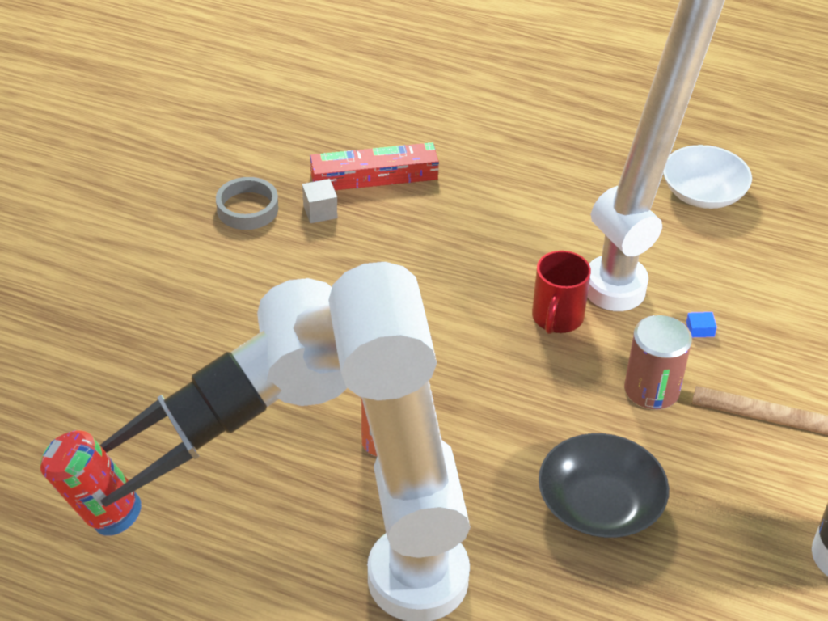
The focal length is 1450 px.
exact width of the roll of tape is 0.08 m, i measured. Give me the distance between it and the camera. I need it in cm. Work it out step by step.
True span ≈ 8.0 cm (your figure)
Edge pixels: (216, 203), (277, 203)
Span in the image = 277 − 216 = 61 px
Depth = focal length × true span / span in the image = 1450 × 8.0 / 61 = 190.2 cm
